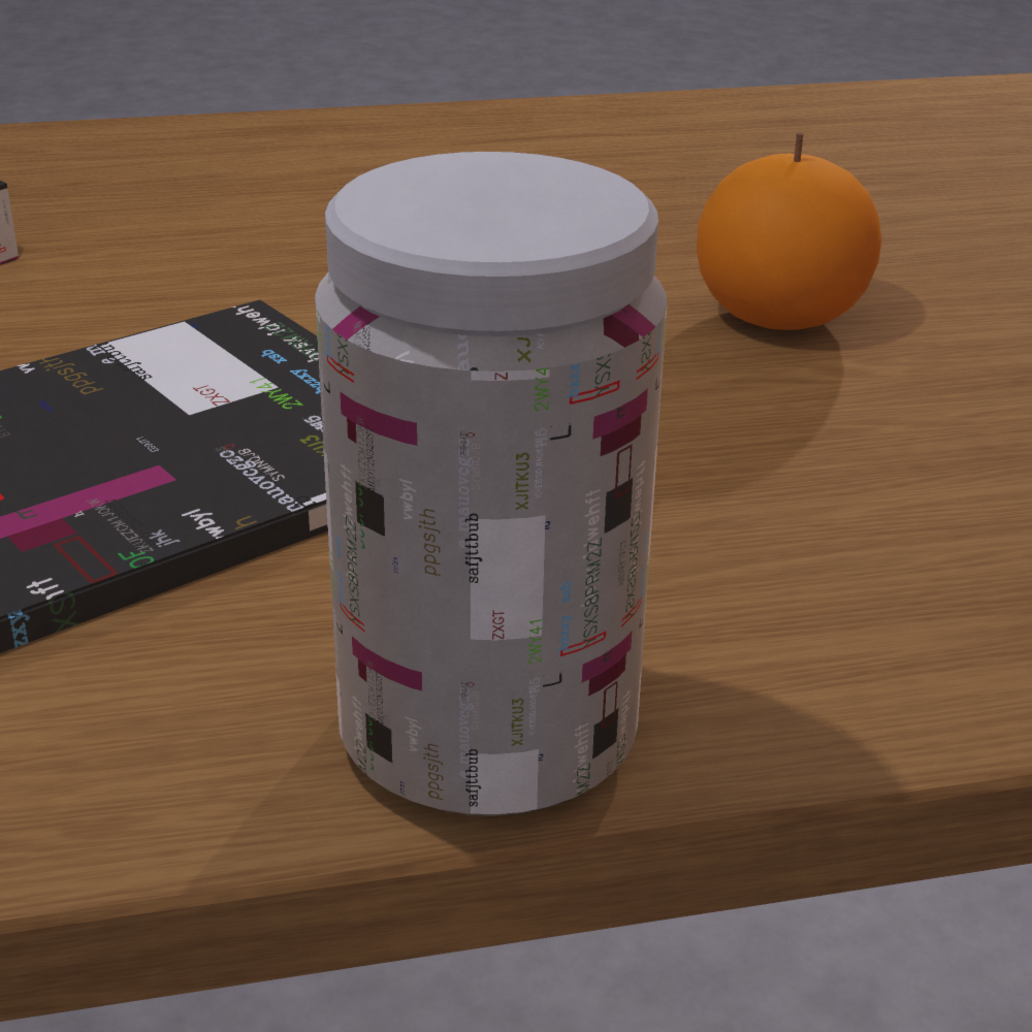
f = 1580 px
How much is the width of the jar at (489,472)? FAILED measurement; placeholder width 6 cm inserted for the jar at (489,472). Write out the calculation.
Depth ≈ 33.7 cm
Opposite edges: (326, 492), (654, 474)
Size in the image = √((654 - 326)² + (492 - 474)²) = 328 px
Physical size = depth · size in the image / focal length = 33.7 · 328 / 1580 = 7.0 cm
